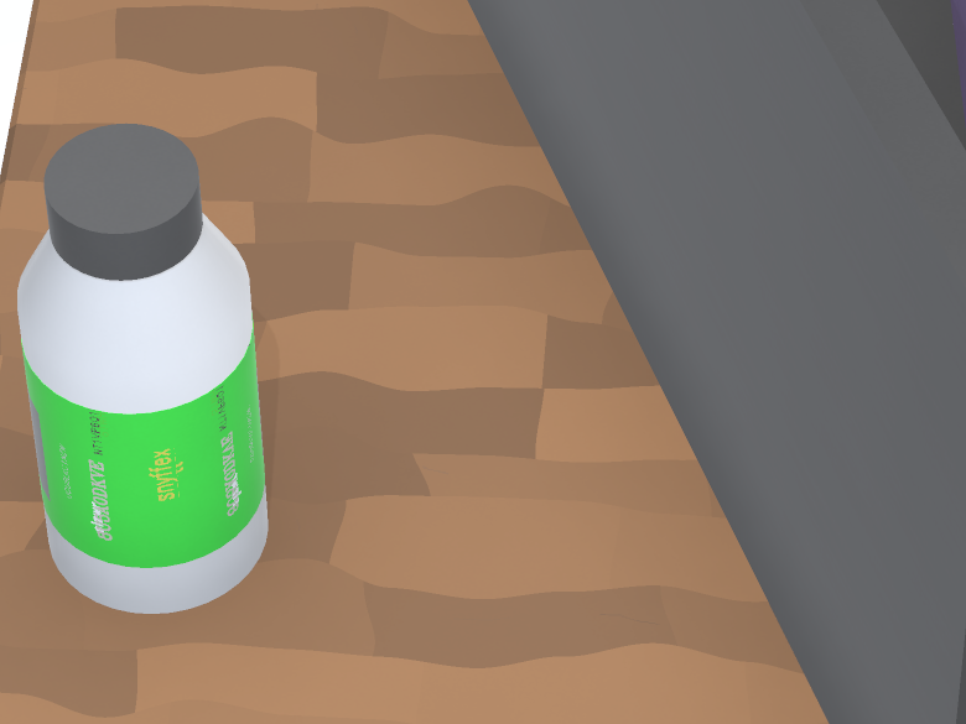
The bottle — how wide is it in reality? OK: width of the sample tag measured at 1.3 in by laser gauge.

1.8 in

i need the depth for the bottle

34 in

